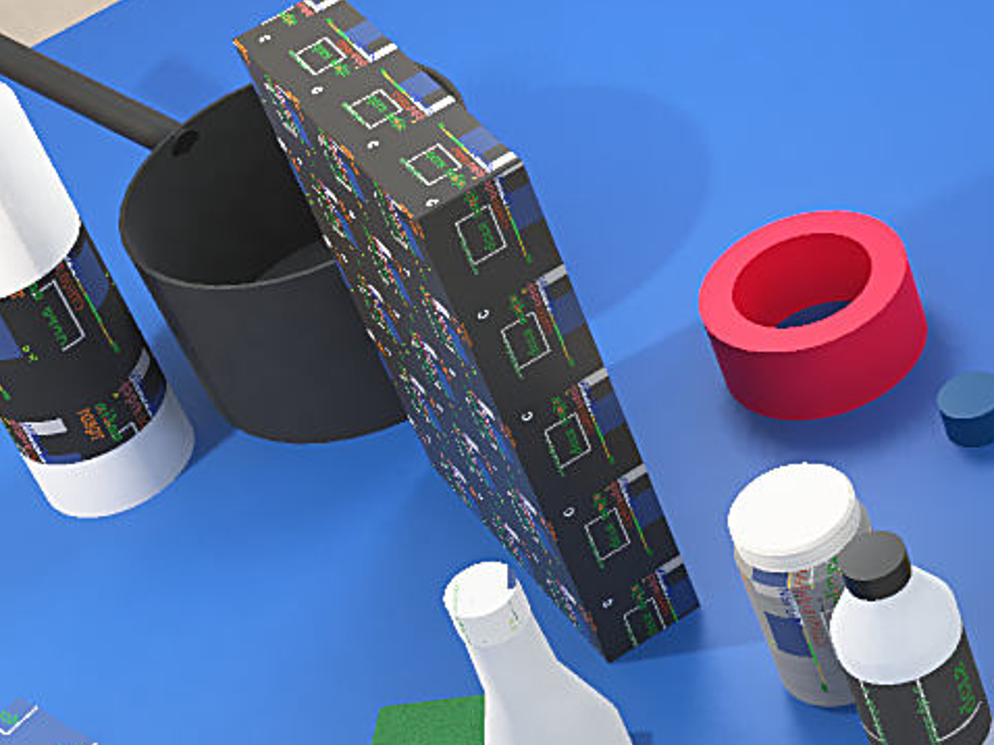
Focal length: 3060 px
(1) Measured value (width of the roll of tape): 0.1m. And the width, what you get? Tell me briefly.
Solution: 0.1m wide.
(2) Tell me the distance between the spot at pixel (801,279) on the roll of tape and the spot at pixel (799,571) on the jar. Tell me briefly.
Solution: I get 0.29m.
